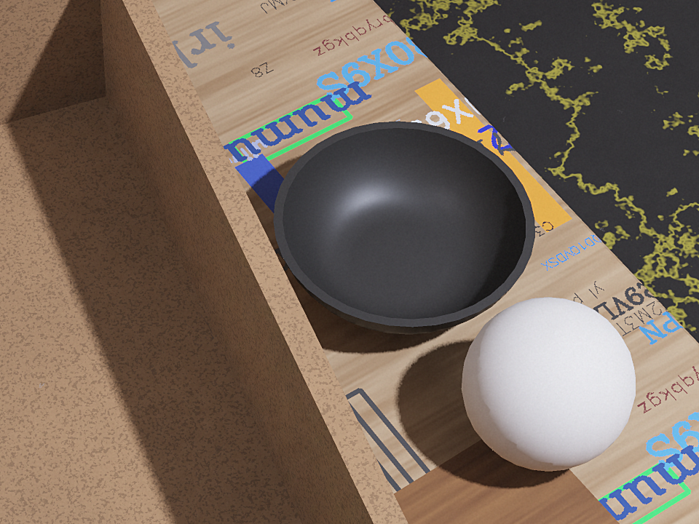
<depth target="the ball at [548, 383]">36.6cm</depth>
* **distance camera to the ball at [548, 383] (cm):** 36.6
